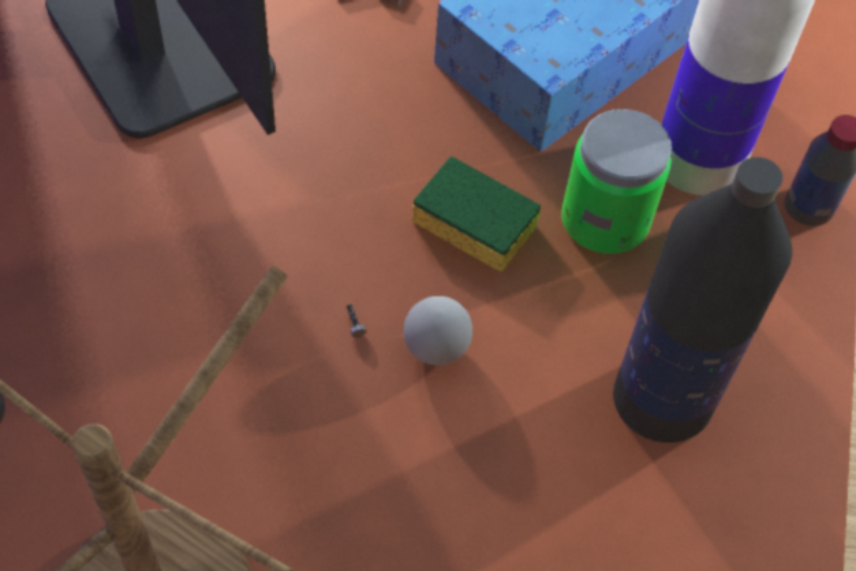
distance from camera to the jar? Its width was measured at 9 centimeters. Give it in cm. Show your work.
True span ≈ 9.0 cm (given)
Opposite edges: (572, 166), (660, 196)
Apparent span = √((660 − 572)² + (196 − 166)²) = 93 px
Focal length ≈ 1320 px
Depth = focal length × true span ÷ apparent span = 1320 × 9.0 ÷ 93 = 127.7 cm
